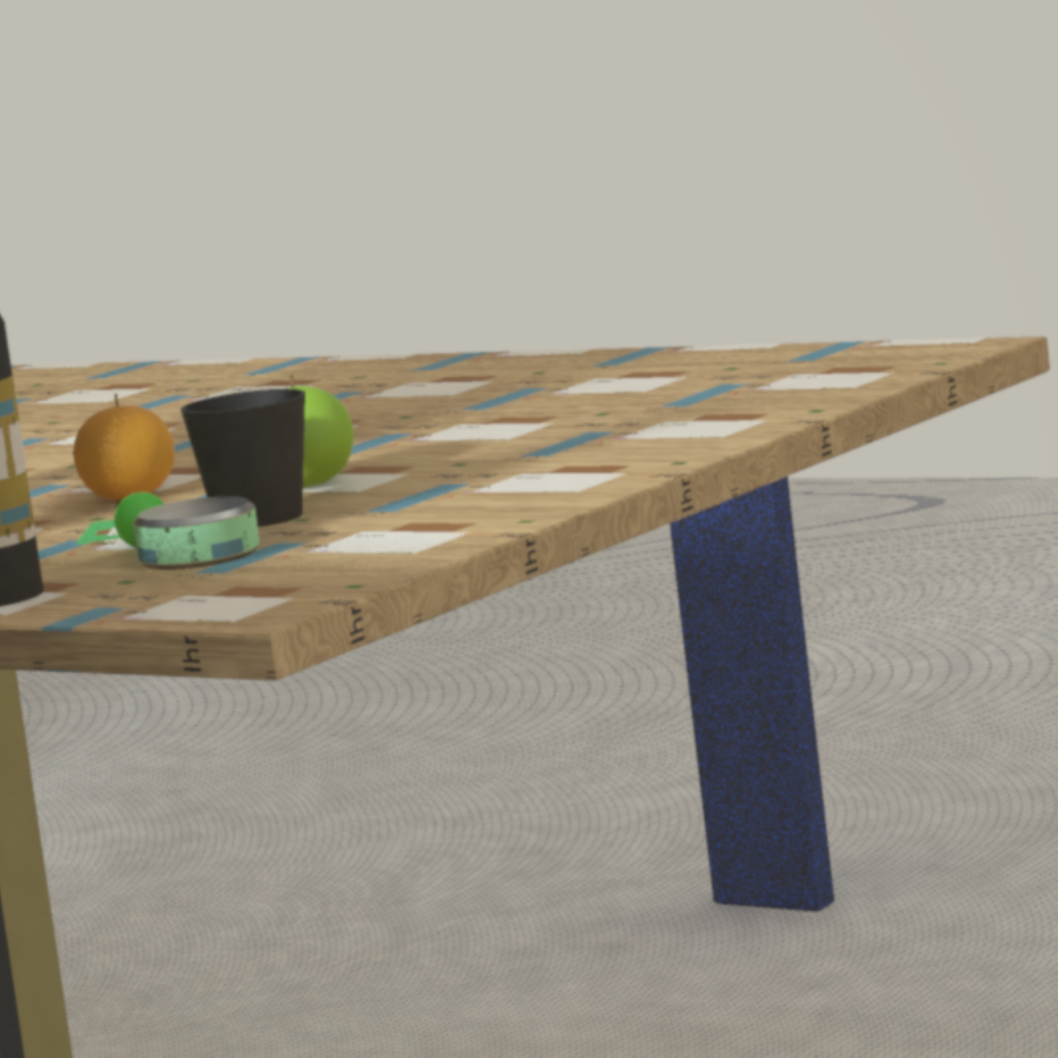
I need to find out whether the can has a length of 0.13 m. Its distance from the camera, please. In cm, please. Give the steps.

Physical size ≈ 8.4 cm
Edges: (135, 541), (256, 524)
Apparent size = √((256 − 135)² + (541 − 524)²) = 122 px
Focal length ≈ 3840 px
Depth = focal length × physical size ÷ apparent size = 3840 × 8.4 ÷ 122 = 264.4 cm
